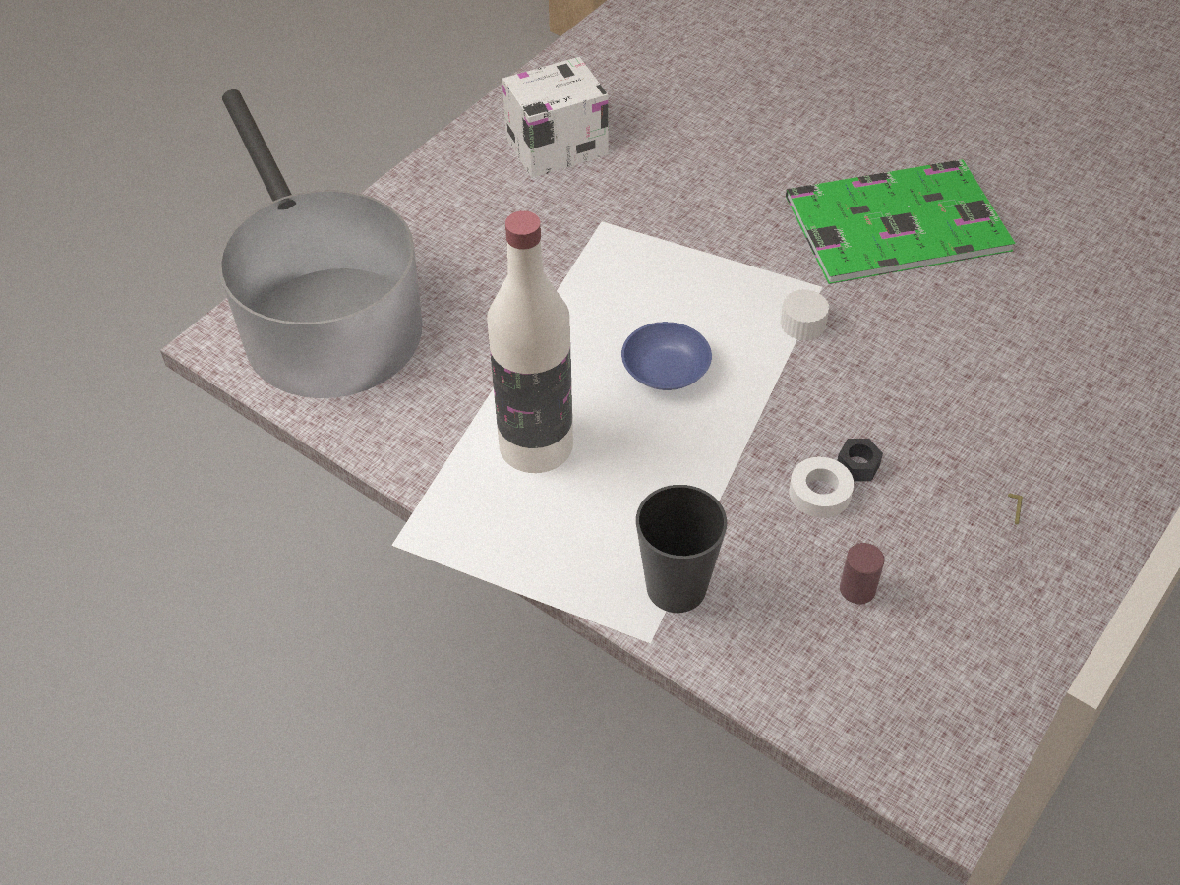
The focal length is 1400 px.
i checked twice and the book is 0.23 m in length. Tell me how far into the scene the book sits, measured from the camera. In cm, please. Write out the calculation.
Actual size: about 23.0 cm (given)
Endpoints: (806, 236), (991, 203)
Size in pixels = sqrt((991 - 806)^2 + (236 - 203)^2) = 188 px
Depth = focal length * actual size / size in pixels = 1400 * 23.0 / 188 = 171.3 cm
